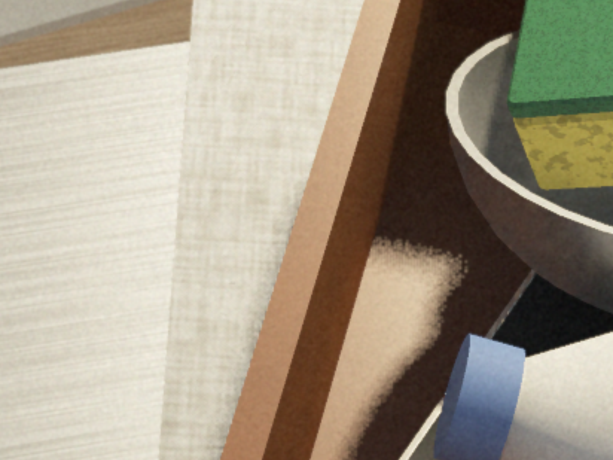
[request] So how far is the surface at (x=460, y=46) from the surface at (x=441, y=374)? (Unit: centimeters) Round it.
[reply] 12 cm
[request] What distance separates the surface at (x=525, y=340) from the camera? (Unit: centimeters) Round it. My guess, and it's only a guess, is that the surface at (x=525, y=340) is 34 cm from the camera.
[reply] 60 cm
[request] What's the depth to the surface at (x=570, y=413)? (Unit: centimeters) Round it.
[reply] 52 cm
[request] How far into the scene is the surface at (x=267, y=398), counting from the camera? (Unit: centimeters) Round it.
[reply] 51 cm
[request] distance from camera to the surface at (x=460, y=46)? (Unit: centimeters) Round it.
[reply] 73 cm
